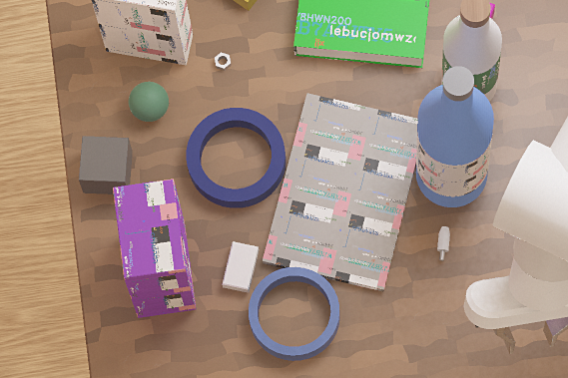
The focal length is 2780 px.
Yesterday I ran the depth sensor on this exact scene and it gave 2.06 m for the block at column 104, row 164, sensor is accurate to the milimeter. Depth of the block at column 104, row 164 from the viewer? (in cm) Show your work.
Distance = 206.0 cm (your figure)
No estimate is needed, so the answer is 206.0 cm.
